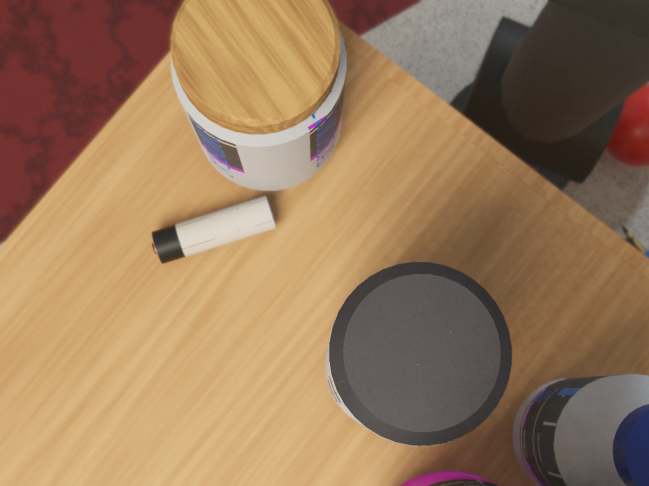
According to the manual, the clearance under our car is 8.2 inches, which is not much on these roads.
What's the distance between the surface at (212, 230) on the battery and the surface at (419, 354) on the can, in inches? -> 5.9
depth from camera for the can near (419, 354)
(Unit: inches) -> 11.2
